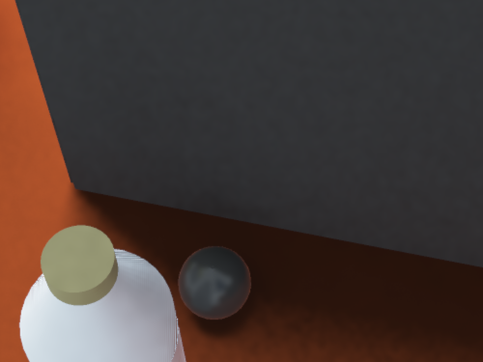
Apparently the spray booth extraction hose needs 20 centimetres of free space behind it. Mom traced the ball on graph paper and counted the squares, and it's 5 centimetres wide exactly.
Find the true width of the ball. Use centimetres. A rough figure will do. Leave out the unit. 5
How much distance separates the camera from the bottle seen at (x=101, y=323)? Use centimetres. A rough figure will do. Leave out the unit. 74
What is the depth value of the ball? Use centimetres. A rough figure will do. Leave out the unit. 94
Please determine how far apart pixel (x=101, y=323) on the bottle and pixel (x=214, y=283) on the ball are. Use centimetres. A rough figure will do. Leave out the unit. 21
